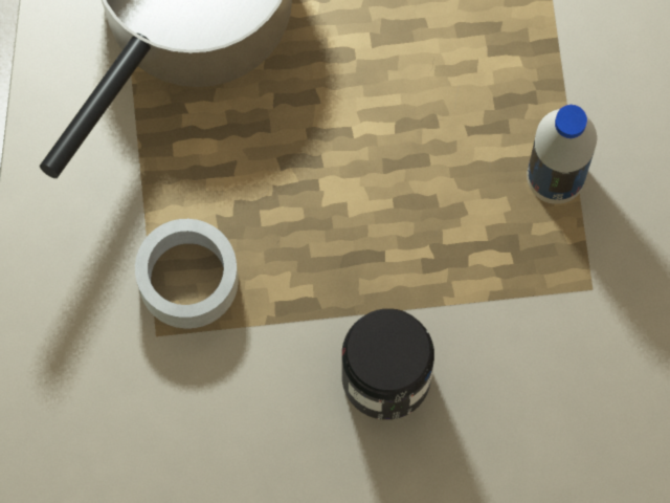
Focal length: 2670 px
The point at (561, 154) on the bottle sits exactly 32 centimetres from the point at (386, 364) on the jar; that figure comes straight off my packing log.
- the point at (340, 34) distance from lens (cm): 335
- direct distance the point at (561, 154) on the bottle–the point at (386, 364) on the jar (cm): 32
